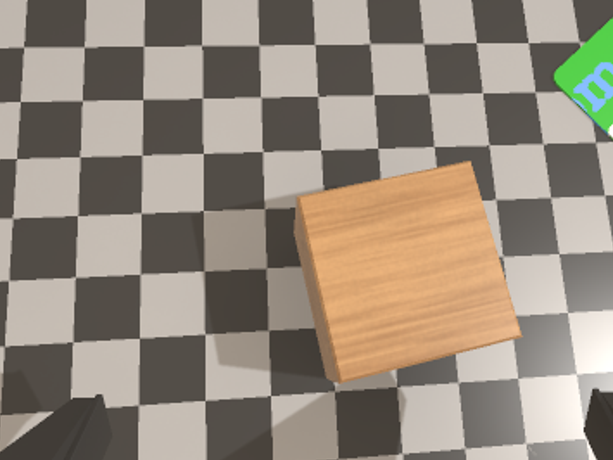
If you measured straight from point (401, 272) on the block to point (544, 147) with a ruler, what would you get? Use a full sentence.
The vector from point (401, 272) on the block to point (544, 147) has a length of 7.2 cm.
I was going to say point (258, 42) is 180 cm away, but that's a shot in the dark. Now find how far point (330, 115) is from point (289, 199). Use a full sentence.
Taking depth into account, point (289, 199) and point (330, 115) are 2.6 cm apart.
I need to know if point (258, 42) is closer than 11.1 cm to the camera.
No.
